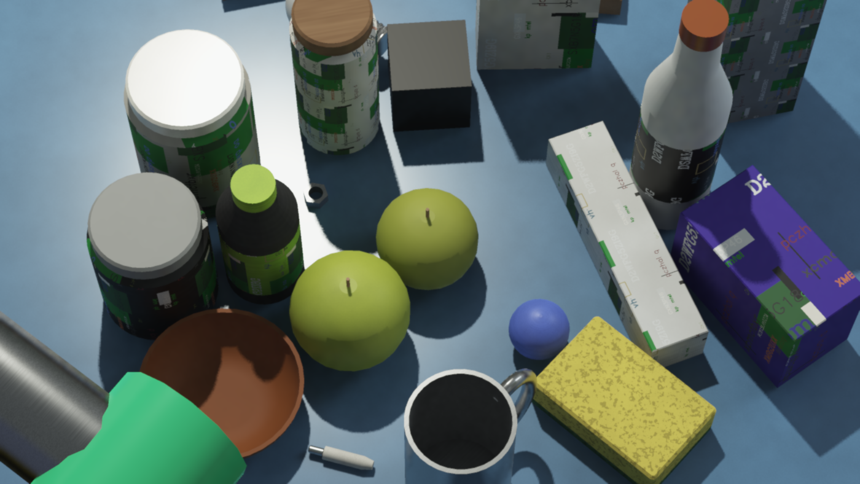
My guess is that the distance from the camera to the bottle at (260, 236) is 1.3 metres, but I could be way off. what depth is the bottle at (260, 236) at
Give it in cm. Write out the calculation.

Actual size ≈ 5.6 cm
Edge pixels: (219, 239), (300, 229)
Size in the image = √((300 - 219)² + (239 - 229)²) = 82 px
Focal length ≈ 2070 px
Depth = focal length · actual size / size in the image = 2070 · 5.6 / 82 = 141.4 cm
